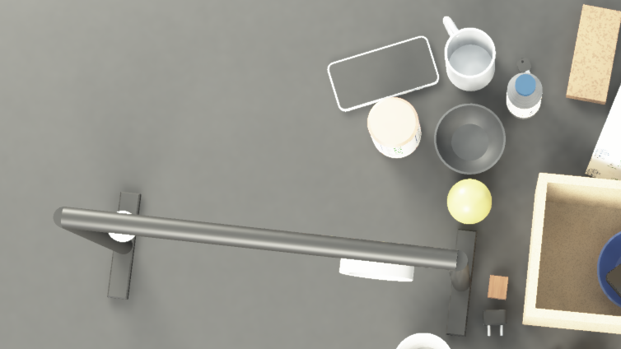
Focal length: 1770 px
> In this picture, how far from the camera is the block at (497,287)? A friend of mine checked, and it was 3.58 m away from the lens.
3.58 m
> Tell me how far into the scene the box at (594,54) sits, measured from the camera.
3.61 m
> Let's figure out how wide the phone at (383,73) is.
0.1 m
